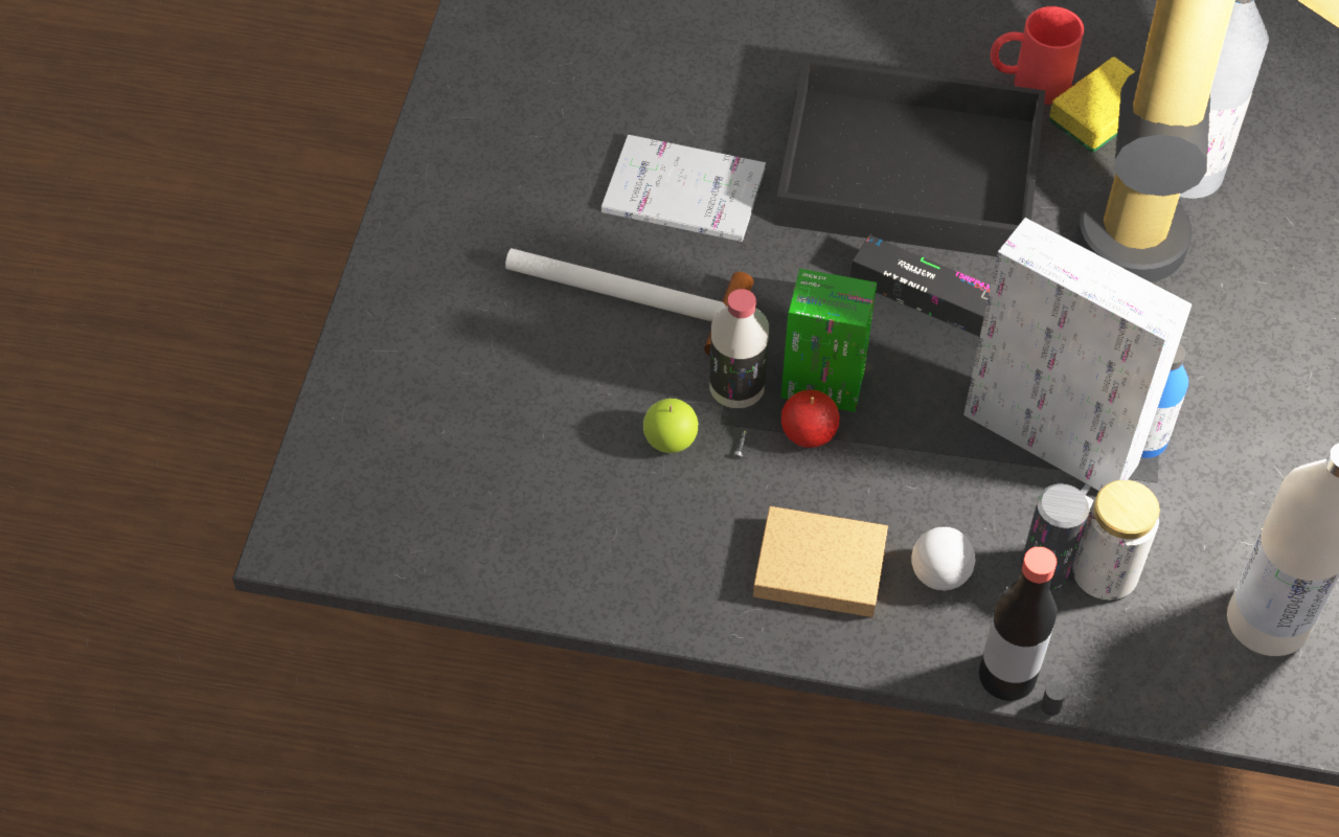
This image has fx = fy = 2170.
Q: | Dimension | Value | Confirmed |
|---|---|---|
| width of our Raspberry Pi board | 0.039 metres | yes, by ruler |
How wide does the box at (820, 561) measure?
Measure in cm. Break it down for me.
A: Distance from the camera ≈ 230.3 cm
Opposite edges: (760, 551), (880, 571)
Size in the image = √((880 − 760)² + (571 − 551)²) = 122 px
True size = distance from the camera × size in the image / focal length = 230.3 × 122 / 2170 = 12.9 cm
